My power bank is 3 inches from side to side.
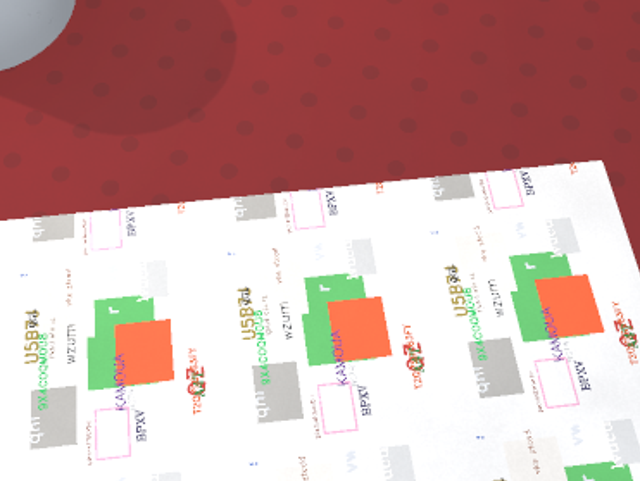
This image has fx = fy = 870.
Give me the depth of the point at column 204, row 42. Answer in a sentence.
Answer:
The camera depth at the point at column 204, row 42 is 12 inches.
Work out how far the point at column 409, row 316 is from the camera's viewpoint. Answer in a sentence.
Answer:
The camera sees the point at column 409, row 316 at a depth of 10 inches.
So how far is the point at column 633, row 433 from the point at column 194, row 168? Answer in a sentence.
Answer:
The straight-line distance between the point at column 633, row 433 and the point at column 194, row 168 is 6 inches.
